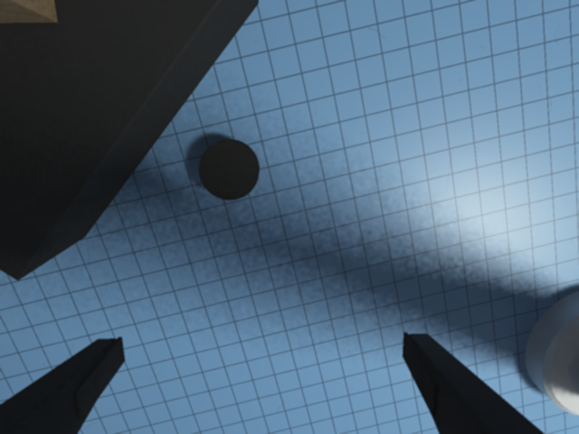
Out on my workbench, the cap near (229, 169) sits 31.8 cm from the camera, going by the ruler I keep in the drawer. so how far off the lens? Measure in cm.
31.8cm
